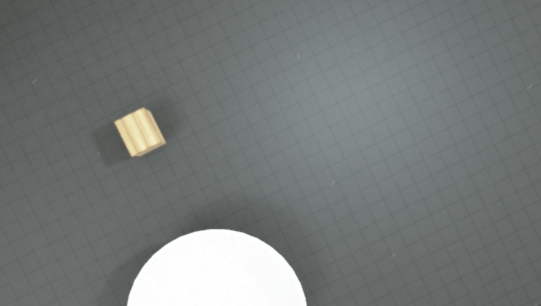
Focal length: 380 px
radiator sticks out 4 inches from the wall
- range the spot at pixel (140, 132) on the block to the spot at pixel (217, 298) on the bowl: 7 inches
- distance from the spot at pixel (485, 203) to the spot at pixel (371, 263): 5 inches
